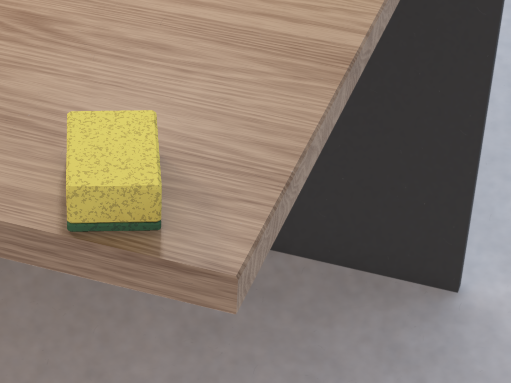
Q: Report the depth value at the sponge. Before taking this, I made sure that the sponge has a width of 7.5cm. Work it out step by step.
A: Real size = 7.5 cm (given)
Endpoints: (66, 171), (160, 170)
Apparent size = √((160 − 66)² + (171 − 170)²) = 94 px
Focal length ≈ 1570 px
Distance from the camera = focal length × real size ÷ apparent size = 1570 × 7.5 ÷ 94 = 125.3 cm
